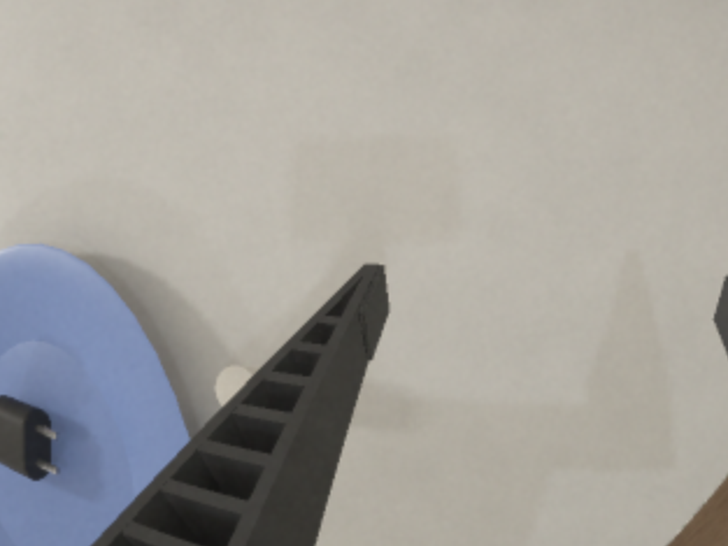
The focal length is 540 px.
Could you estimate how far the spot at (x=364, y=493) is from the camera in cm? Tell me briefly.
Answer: 22.1cm.
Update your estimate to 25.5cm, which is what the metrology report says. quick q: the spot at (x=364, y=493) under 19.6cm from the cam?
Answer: no
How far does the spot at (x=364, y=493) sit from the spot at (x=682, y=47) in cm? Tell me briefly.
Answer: Straight line: 29.8cm.
